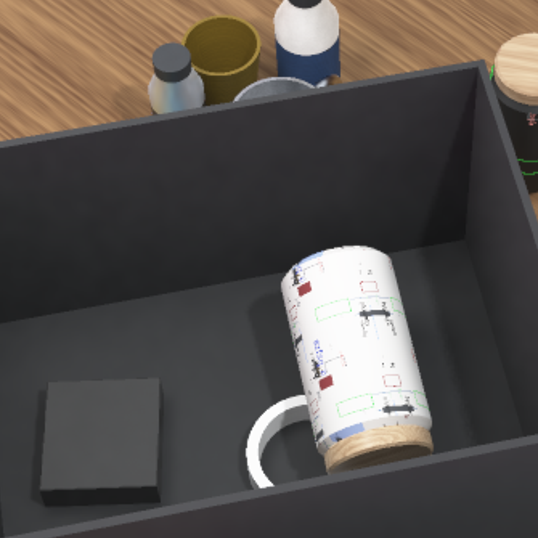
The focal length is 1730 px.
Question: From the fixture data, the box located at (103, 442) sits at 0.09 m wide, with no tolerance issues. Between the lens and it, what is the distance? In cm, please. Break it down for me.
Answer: Real size ~ 9.0 cm, as given
Opposite edges: (44, 442), (161, 442)
Size in the image = 161 - 44 = 117 px
Distance from the camera = focal length * real size / size in the image = 1730 * 9.0 / 117 = 133.1 cm
